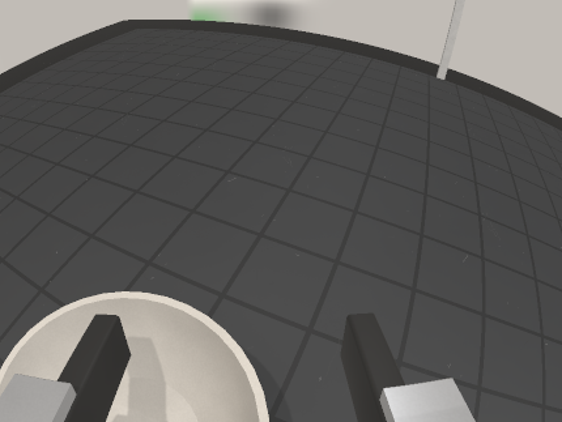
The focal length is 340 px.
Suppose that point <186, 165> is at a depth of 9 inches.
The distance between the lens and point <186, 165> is 9 inches.
